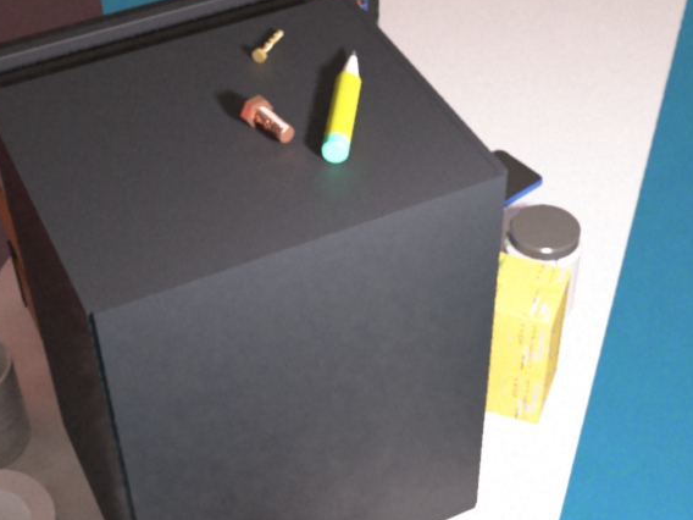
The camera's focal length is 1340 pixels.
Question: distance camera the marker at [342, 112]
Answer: It's 35.1 inches away.

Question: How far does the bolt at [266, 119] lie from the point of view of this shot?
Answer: The bolt at [266, 119] sits about 35.2 inches away.

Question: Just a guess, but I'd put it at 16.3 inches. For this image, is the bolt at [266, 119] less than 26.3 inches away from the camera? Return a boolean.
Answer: False

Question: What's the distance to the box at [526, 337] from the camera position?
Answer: 43.9 inches from the camera.

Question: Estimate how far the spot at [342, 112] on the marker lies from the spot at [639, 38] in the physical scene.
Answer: It comes to 32.3 inches.

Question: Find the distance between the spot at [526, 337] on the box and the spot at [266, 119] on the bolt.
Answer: Close to 13.3 inches.

